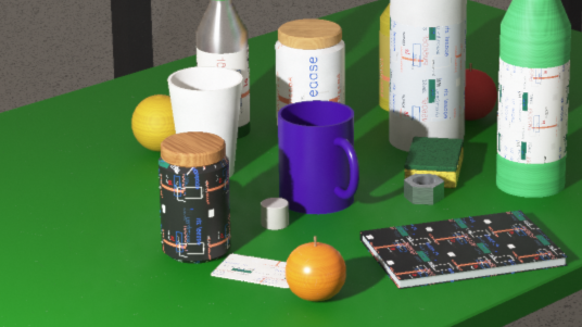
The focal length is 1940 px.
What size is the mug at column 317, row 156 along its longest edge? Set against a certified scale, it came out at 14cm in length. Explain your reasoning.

Real size ≈ 14.0 cm (from the question)
So the length is 14.0 cm.
